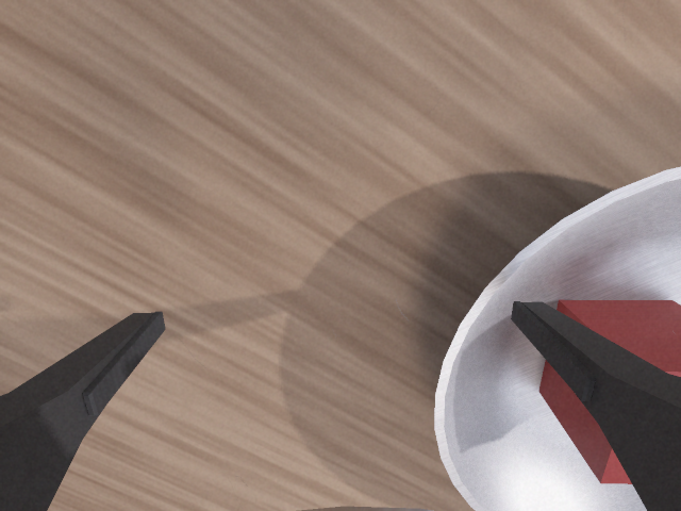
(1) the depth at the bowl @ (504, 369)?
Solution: 0.146 metres
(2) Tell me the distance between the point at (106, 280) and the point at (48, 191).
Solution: 0.035 metres
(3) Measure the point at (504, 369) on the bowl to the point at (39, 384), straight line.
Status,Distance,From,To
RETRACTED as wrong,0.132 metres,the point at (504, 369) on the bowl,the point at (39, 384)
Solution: 0.139 metres
